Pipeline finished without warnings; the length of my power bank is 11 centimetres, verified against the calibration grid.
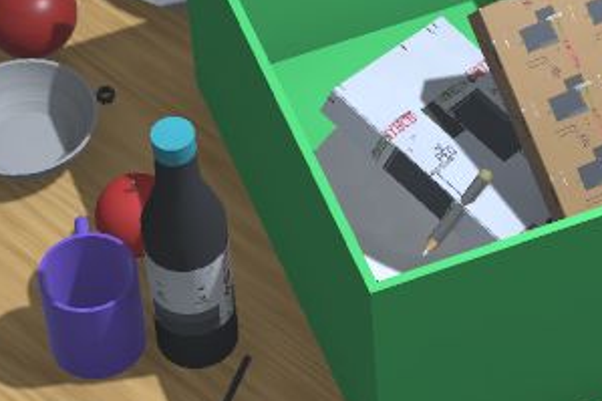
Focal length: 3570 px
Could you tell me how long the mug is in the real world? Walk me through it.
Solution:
Distance from the camera: about 257.7 cm
Edges: (79, 216), (102, 378)
Apparent size = sqrt((102 - 79)^2 + (378 - 216)^2) = 164 px
Actual size = distance from the camera * apparent size / focal length = 257.7 * 164 / 3570 = 11.8 cm
